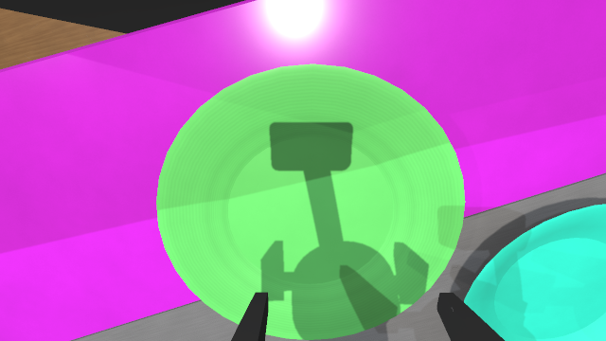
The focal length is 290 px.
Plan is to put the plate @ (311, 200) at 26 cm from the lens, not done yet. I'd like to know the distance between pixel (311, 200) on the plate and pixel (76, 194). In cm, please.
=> Approximately 17 cm
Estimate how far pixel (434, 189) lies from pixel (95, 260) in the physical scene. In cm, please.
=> Approximately 26 cm
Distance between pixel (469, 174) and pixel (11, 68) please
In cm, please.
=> Approximately 30.8 cm
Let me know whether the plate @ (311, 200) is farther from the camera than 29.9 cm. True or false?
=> False
